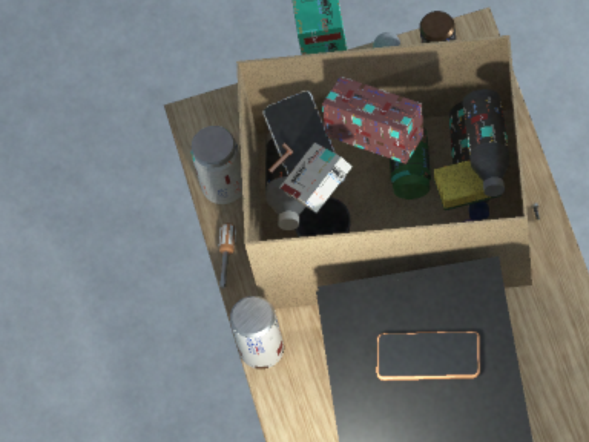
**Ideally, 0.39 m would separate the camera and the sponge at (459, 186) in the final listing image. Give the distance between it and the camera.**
About 3.99 m.

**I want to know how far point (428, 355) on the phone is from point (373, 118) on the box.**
The distance is about 0.36 m.

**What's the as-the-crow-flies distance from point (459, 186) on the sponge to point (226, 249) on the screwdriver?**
My estimate is 0.37 m.

